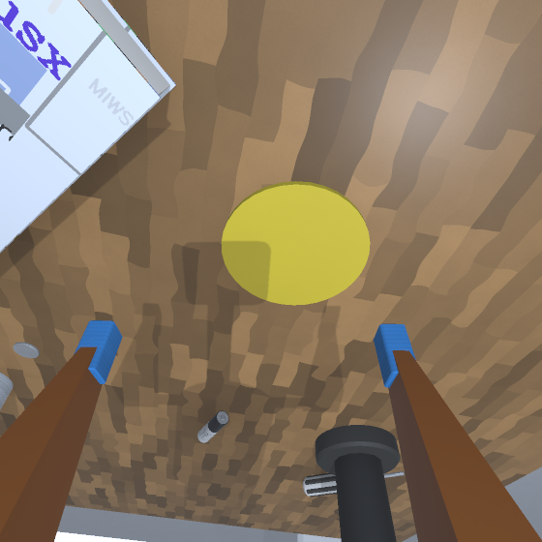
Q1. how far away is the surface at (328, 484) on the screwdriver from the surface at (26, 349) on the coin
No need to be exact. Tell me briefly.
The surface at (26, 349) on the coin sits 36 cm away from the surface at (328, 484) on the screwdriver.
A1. From what you told me, 36 cm.

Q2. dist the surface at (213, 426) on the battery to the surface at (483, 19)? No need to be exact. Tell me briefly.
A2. It comes to 35 cm.

